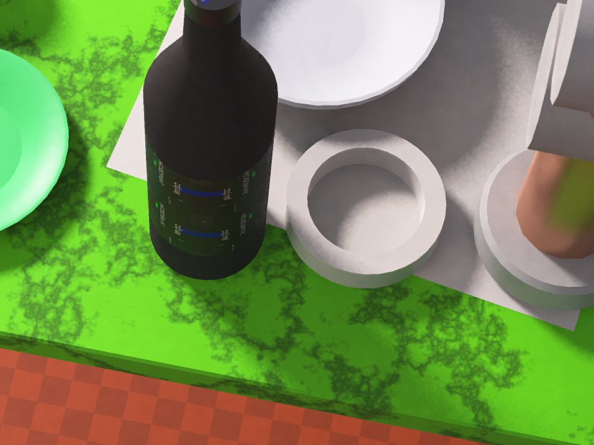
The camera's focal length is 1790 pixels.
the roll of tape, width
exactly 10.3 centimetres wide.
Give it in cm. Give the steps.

Real span: about 10.3 cm (from the question)
So the width is 10.3 cm.
